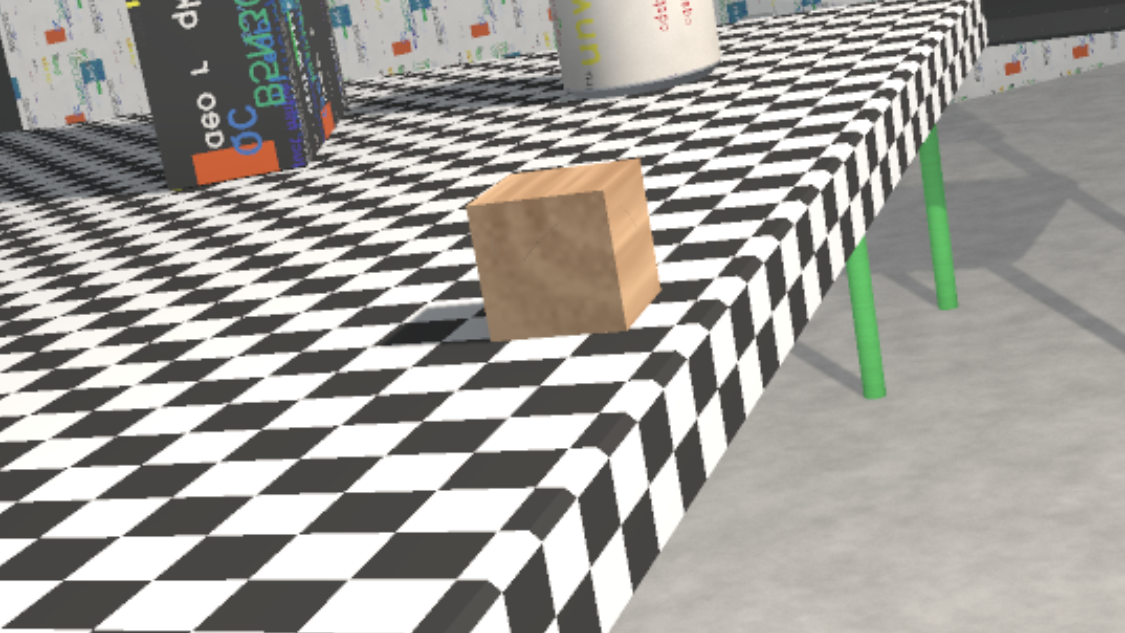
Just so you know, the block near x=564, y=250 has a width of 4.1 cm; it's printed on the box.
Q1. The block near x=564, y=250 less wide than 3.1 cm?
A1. Nope

